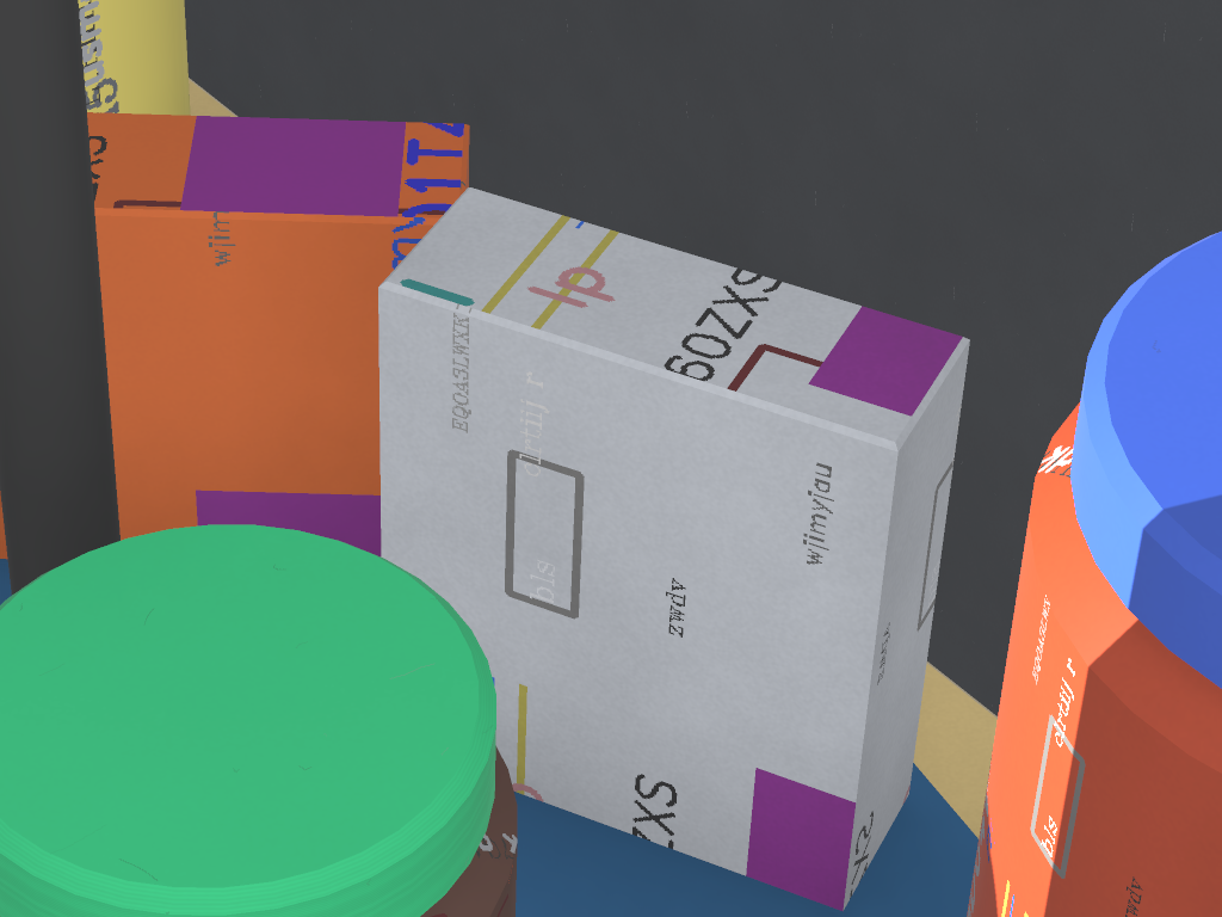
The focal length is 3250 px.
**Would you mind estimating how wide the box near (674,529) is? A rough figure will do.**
8 centimetres

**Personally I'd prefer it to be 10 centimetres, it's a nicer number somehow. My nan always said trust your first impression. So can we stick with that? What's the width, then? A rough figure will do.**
8 centimetres

